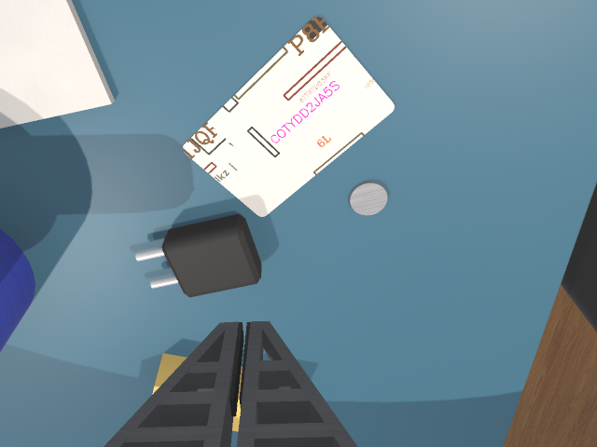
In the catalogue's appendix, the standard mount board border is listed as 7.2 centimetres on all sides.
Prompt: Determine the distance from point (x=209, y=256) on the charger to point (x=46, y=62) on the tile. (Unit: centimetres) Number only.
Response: 10.9

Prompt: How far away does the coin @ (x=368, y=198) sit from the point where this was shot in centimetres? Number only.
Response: 23.7

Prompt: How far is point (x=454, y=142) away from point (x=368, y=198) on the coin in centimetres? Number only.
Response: 4.8

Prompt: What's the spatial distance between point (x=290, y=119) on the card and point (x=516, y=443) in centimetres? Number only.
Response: 223.7

